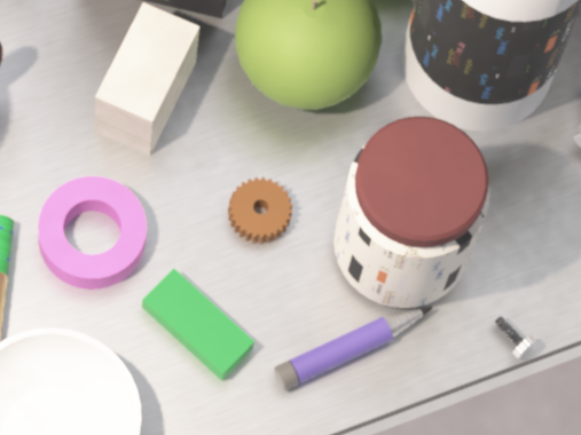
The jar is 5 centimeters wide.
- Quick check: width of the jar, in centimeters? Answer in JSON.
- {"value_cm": 5}
